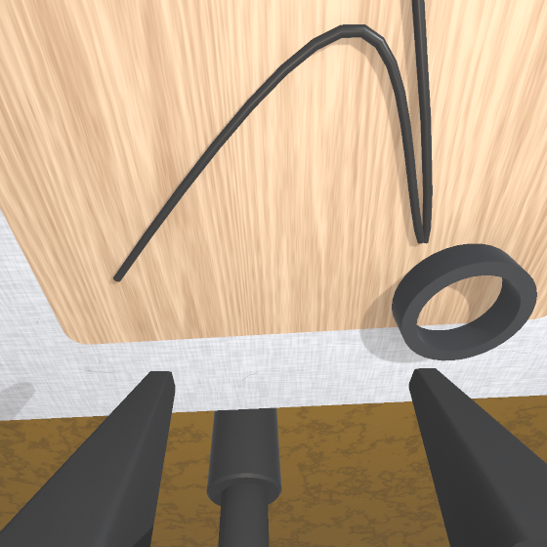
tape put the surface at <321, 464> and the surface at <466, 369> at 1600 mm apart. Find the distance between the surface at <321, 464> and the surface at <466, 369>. 1600 mm
